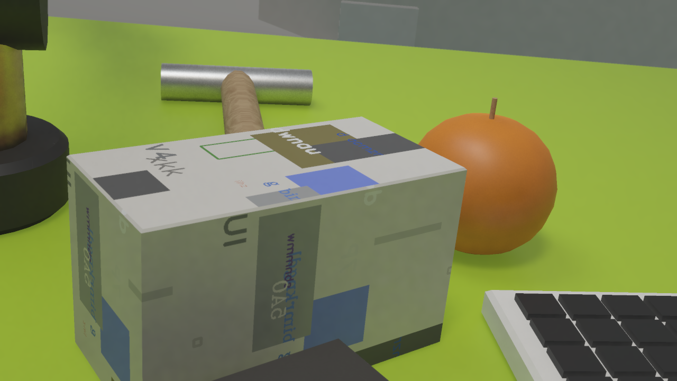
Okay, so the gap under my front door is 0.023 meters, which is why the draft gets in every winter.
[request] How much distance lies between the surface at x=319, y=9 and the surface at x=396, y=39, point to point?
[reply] 2.112 meters.
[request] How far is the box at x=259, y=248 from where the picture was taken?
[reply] 0.251 meters.
